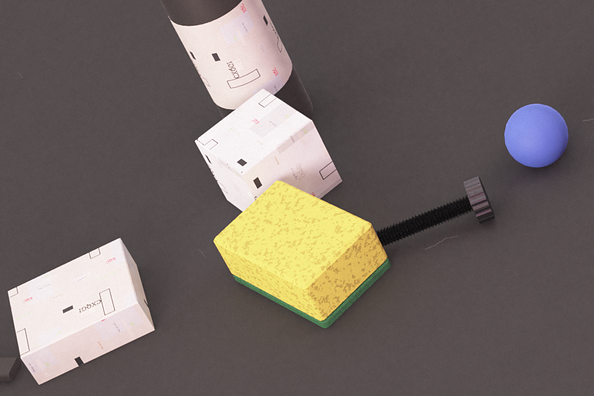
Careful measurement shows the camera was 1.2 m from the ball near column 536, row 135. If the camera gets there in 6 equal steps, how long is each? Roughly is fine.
0.2 m
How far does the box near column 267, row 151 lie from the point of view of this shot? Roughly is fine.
1.2 m
